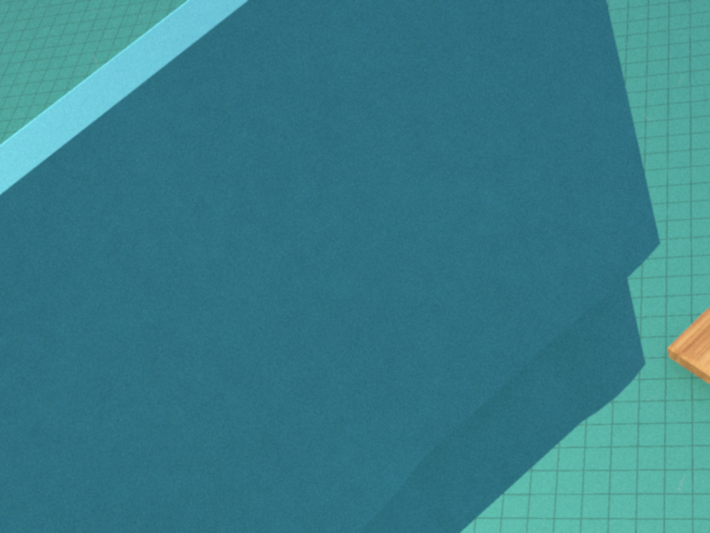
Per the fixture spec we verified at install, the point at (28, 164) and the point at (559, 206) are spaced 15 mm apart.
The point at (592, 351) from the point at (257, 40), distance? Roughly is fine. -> 20 cm
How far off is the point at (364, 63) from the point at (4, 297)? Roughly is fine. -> 9 cm
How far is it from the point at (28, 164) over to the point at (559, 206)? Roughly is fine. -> I think there's been a mix-up: it looks like 15 cm, not 15 mm.
